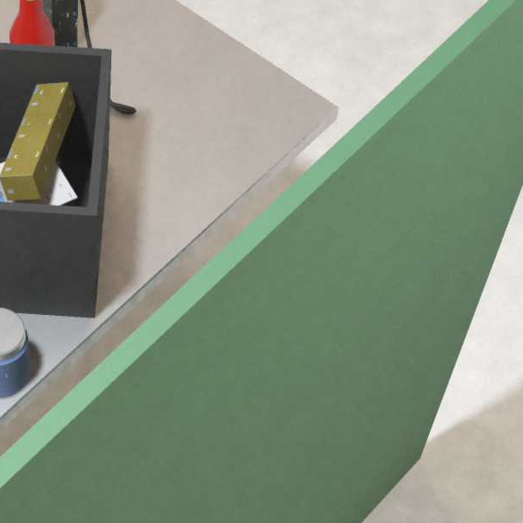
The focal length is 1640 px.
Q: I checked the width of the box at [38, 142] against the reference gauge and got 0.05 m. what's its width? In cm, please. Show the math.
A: Physical span = 5.0 cm (your figure)
Answer: 5.0 cm
